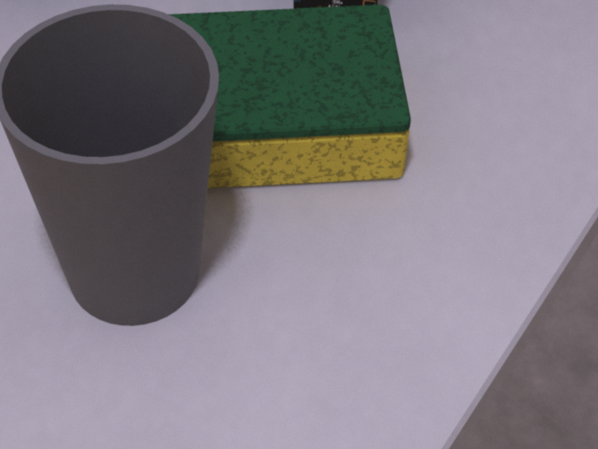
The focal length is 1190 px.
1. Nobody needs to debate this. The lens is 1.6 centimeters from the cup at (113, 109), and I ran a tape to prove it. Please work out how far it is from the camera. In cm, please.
About 45.6 centimeters, going by the photo. Is 1.6 centimeters a typo?
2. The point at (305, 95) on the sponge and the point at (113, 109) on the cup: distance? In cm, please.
about 8.8 centimeters
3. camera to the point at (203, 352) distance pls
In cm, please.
about 46.5 centimeters
